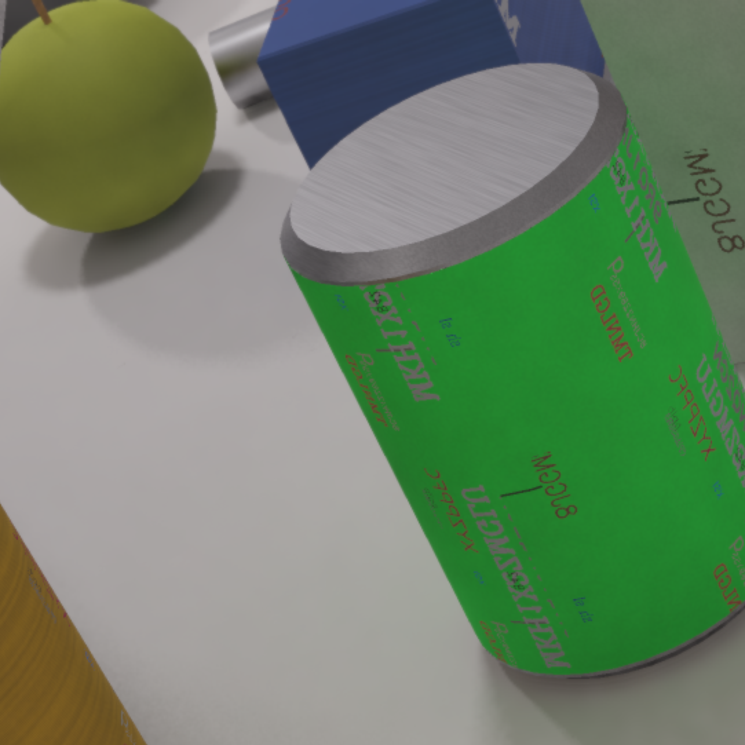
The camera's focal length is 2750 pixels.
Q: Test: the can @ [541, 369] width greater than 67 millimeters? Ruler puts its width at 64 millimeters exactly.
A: No.
